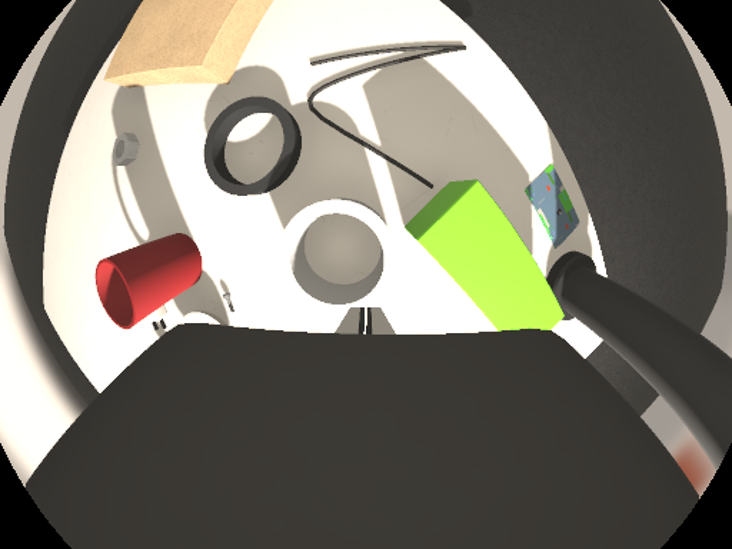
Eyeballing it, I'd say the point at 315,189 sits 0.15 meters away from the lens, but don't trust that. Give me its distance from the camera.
approximately 0.224 meters
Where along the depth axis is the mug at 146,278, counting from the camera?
approximately 0.16 meters
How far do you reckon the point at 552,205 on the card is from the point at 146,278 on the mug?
approximately 0.416 meters
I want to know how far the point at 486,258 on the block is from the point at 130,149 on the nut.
approximately 0.413 meters
